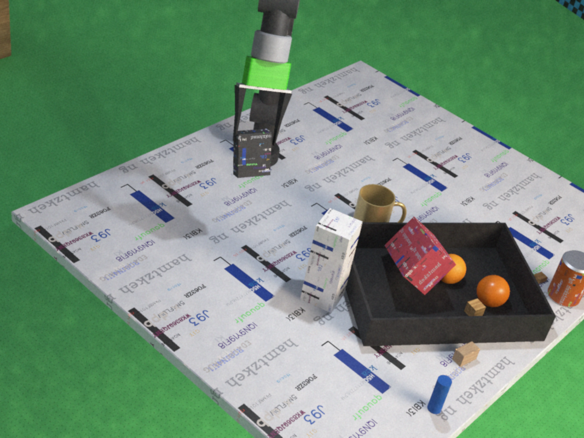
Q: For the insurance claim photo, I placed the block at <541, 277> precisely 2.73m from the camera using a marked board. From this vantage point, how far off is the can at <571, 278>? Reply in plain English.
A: Relative to the camera, the can at <571, 278> sits at a depth of 2.6m.
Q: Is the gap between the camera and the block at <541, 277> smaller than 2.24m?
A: No.
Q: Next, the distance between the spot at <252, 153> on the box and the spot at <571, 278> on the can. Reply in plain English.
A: The vector from the spot at <252, 153> on the box to the spot at <571, 278> on the can has a length of 0.96m.
